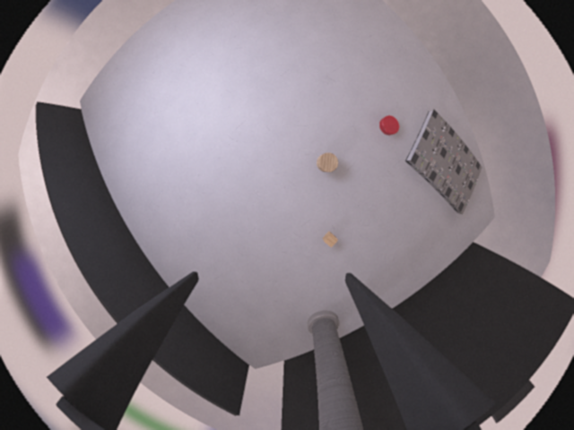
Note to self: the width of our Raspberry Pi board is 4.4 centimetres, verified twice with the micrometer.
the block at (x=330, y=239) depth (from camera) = 42.6 centimetres
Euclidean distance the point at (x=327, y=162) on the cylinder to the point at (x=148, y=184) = 44.8 centimetres
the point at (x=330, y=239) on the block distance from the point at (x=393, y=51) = 52.4 centimetres
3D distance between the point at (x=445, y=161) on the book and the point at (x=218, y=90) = 58.1 centimetres
